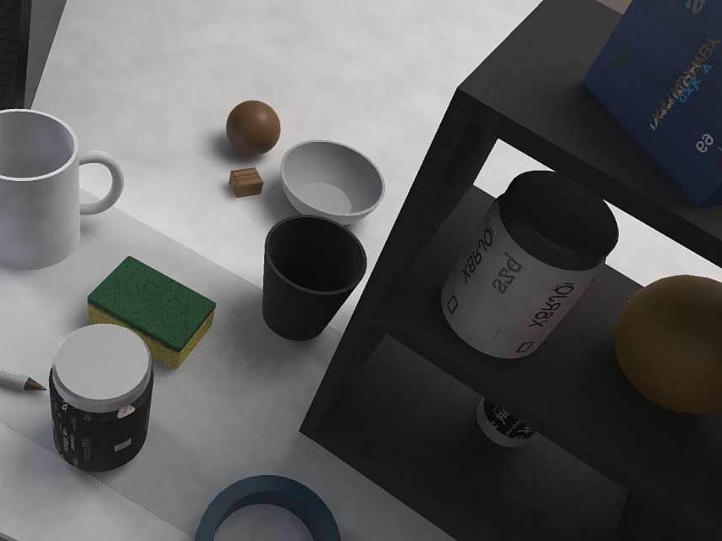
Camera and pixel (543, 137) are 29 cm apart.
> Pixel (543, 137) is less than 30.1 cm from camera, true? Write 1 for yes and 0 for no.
1
